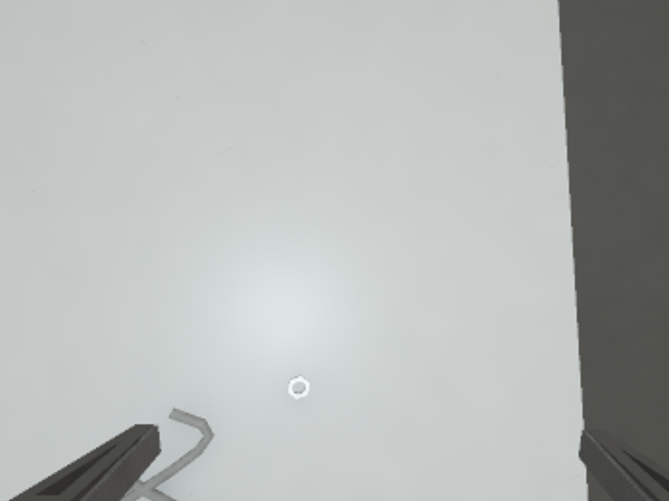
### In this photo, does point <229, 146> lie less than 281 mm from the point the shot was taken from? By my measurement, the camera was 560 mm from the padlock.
Yes

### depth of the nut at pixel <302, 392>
191 mm

